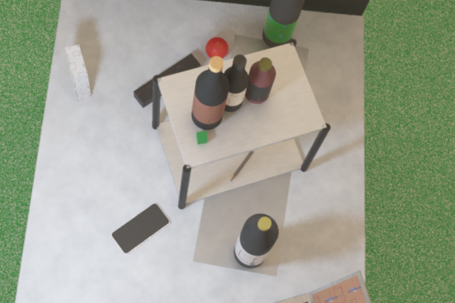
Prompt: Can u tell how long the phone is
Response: 0.15 m

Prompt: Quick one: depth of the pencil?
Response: 2.34 m

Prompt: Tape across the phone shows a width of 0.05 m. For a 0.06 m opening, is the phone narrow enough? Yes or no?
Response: Yes

